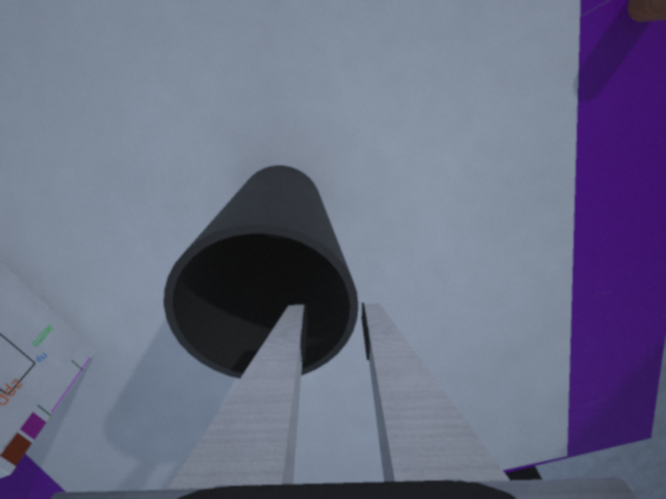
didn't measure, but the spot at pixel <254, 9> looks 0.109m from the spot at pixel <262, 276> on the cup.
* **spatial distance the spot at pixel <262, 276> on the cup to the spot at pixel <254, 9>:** 0.127m
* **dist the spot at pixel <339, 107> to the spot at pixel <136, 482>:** 0.358m
